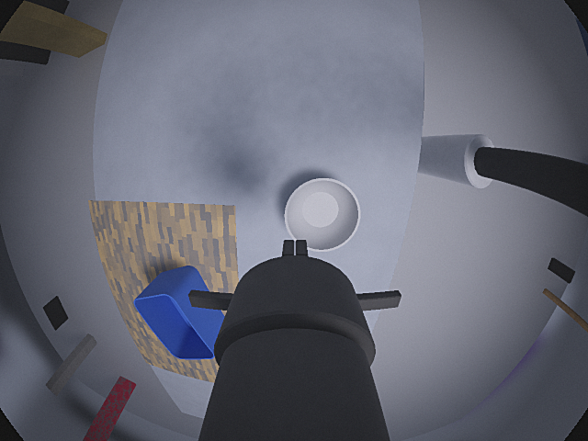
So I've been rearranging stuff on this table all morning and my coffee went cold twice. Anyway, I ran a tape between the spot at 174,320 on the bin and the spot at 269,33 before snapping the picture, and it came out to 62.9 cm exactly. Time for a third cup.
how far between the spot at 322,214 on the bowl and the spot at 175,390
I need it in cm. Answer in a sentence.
Going straight from the spot at 322,214 on the bowl to the spot at 175,390 covers 94 cm.
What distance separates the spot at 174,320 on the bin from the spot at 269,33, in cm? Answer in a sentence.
The spot at 174,320 on the bin and the spot at 269,33 are 62.9 cm apart.
